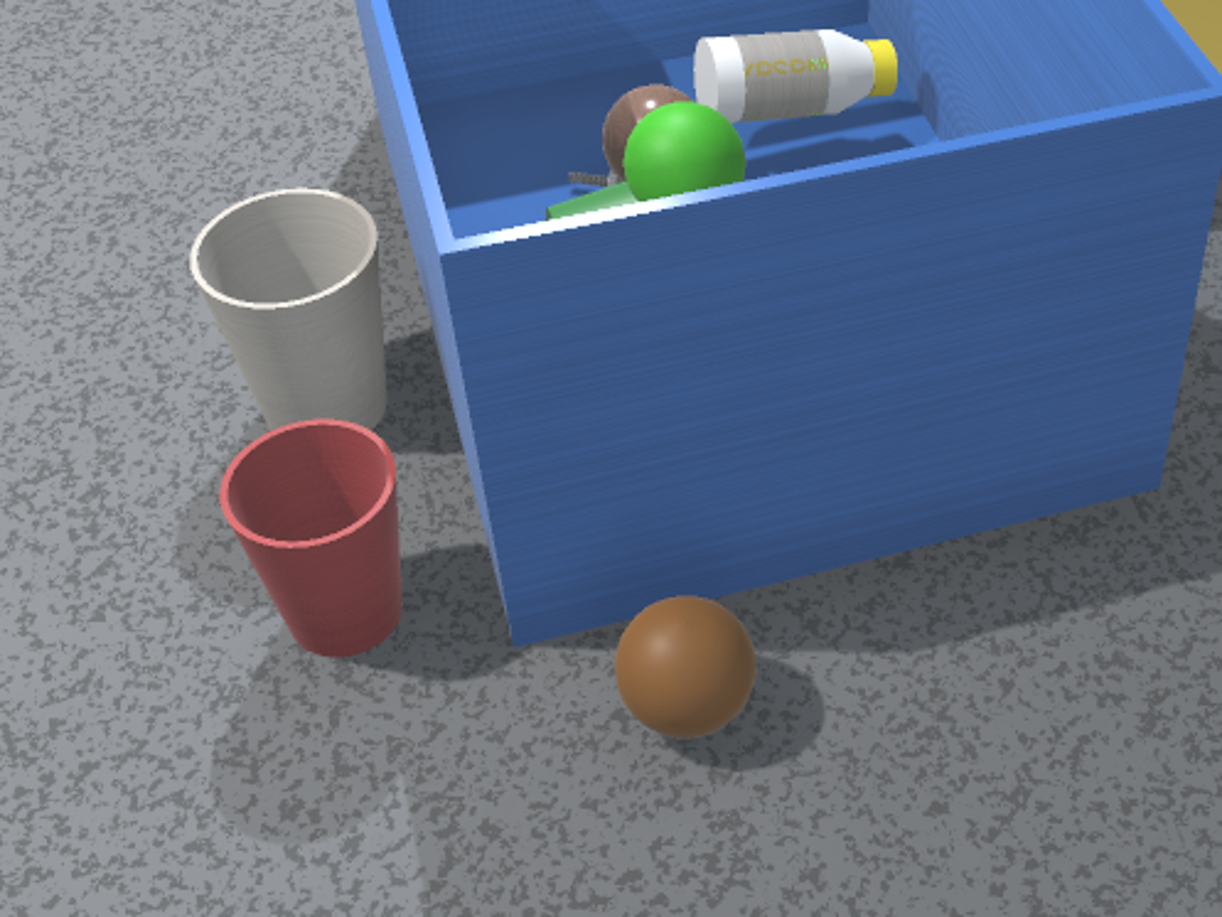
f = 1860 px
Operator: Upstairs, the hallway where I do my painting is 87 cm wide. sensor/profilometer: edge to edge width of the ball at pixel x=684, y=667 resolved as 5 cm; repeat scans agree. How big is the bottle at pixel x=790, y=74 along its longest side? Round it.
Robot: 10 cm
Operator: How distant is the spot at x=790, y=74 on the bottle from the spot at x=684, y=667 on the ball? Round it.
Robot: 34 cm
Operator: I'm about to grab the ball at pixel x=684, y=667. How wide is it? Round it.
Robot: 5 cm
